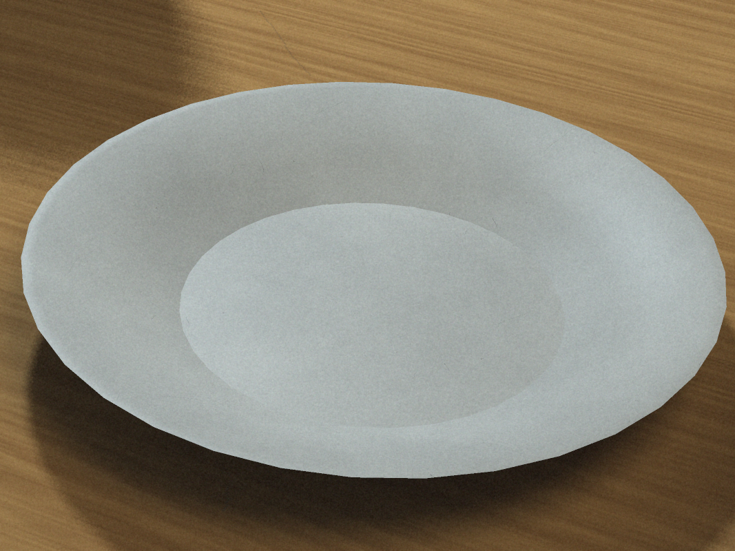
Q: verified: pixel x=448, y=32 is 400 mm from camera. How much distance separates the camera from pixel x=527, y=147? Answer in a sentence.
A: The depth at pixel x=527, y=147 is 335 mm.
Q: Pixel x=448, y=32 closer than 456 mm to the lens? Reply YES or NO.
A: YES.
